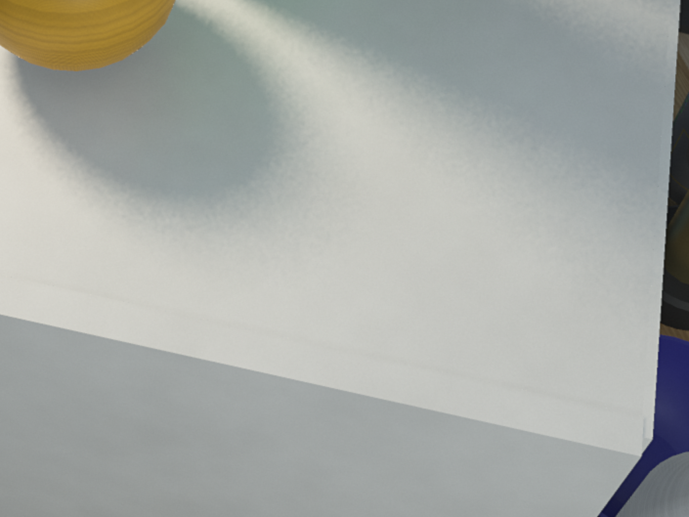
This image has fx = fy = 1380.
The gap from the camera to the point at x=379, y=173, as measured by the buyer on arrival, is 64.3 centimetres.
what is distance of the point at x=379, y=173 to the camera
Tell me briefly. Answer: It's 64.3 centimetres, as stated.
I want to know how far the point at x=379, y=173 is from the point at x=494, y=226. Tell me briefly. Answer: It comes to 5.8 centimetres.
